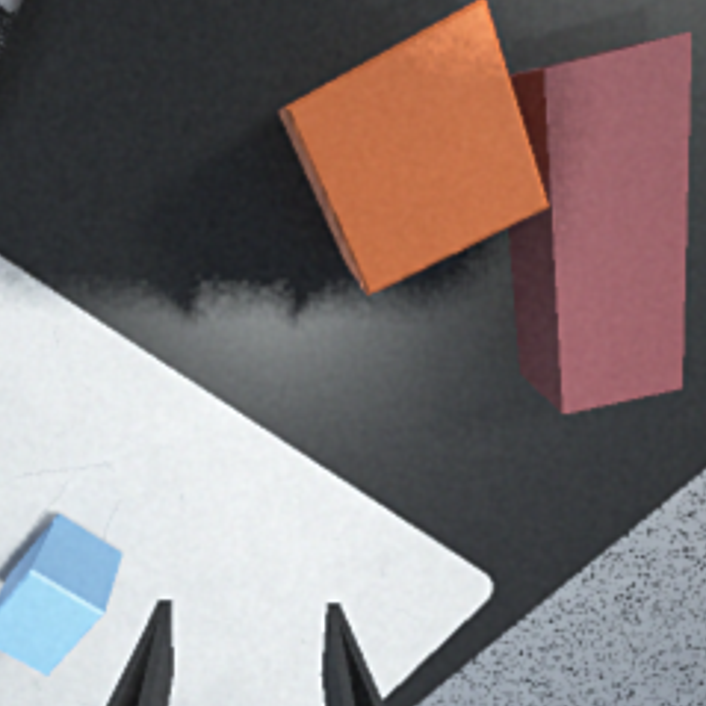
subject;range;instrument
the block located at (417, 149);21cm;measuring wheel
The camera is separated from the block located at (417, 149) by 21cm.
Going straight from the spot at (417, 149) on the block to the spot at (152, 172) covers 10cm.
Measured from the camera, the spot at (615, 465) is 32cm away.
